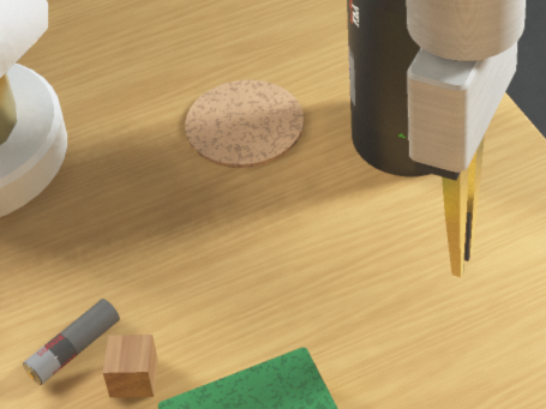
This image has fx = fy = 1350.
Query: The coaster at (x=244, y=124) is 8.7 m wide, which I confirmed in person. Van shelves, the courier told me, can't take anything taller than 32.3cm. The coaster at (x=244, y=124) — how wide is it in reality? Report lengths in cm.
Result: 8.7 m can't be right. It looks like about 8.7cm.
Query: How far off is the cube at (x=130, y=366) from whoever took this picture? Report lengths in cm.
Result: 82.4cm
